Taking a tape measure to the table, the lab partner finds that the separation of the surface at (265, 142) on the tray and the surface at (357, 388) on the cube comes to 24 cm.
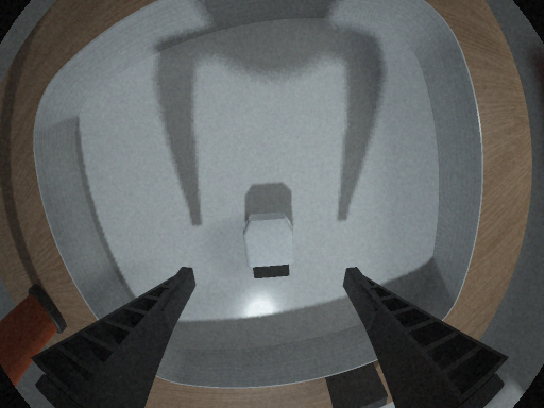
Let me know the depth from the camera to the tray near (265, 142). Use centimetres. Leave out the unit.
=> 9.4
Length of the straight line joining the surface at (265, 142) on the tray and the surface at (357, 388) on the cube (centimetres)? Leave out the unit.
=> 24
